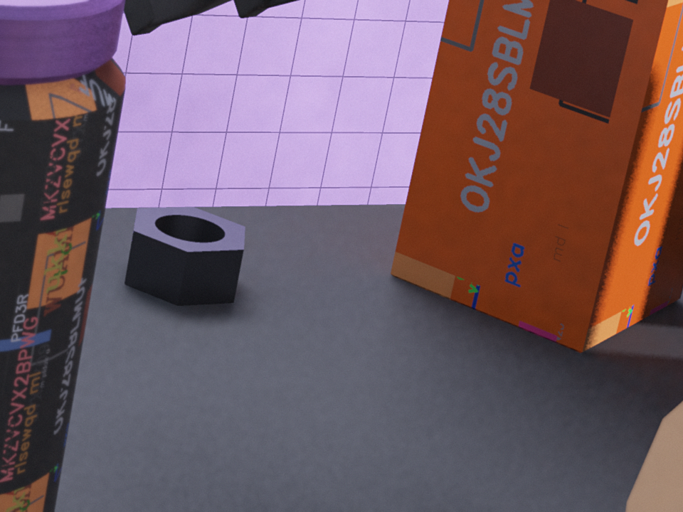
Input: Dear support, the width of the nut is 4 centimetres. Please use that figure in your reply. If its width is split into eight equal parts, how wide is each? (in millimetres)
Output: 5 millimeters
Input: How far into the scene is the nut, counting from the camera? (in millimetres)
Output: ~910 millimeters
